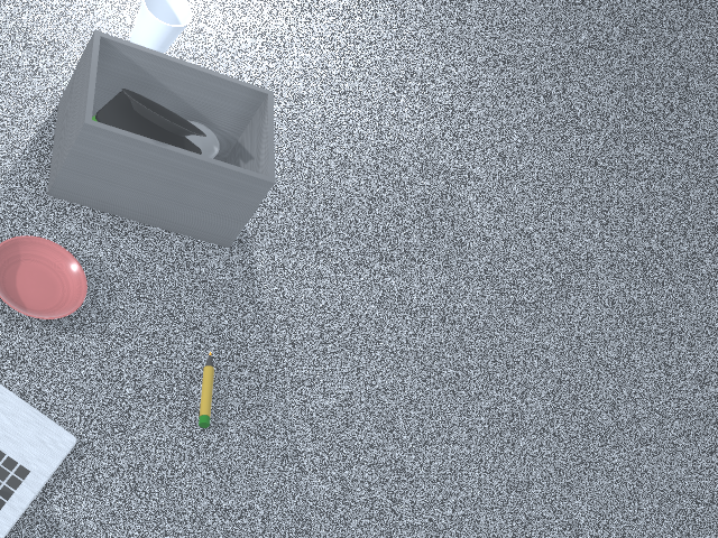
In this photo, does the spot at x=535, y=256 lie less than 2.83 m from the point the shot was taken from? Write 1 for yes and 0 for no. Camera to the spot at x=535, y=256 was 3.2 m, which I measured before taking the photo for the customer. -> 0
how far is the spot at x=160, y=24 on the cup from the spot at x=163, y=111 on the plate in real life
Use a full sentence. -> Between the spot at x=163, y=111 on the plate and the spot at x=160, y=24 on the cup, the distance is 0.26 m.
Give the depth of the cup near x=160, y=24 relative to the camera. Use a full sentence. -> Seen from the camera, the cup near x=160, y=24 lies at a depth of 2.85 m.
